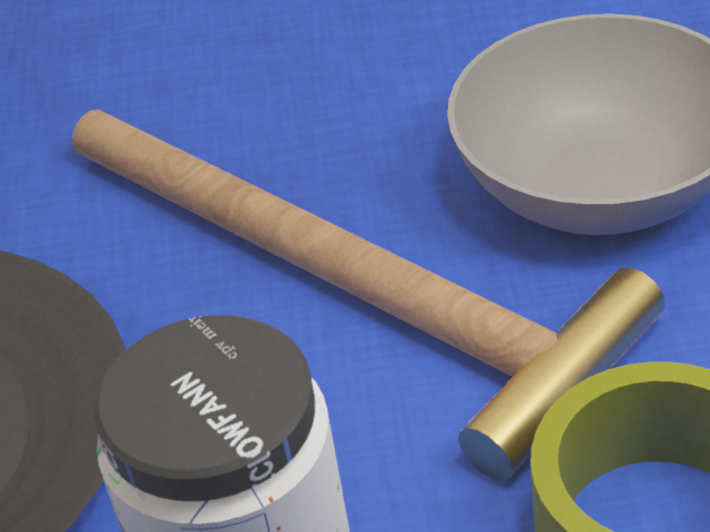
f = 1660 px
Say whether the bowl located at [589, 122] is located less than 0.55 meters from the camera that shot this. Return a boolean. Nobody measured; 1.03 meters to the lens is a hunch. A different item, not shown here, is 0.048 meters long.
False

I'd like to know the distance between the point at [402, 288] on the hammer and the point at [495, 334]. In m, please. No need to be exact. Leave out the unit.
0.05

